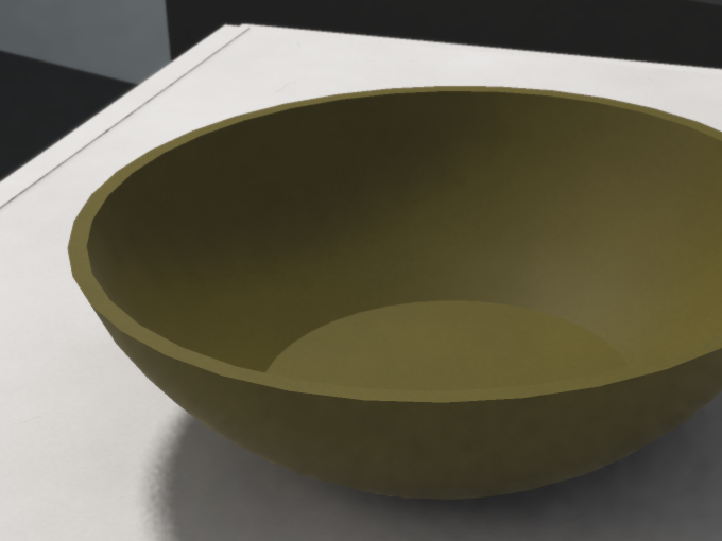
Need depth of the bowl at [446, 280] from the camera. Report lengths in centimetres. 32.8
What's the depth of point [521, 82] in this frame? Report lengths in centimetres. 44.1
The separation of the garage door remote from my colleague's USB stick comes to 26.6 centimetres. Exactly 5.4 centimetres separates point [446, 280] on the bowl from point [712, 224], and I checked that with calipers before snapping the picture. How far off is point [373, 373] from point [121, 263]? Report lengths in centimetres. 4.9
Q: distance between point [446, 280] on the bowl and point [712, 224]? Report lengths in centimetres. 5.4
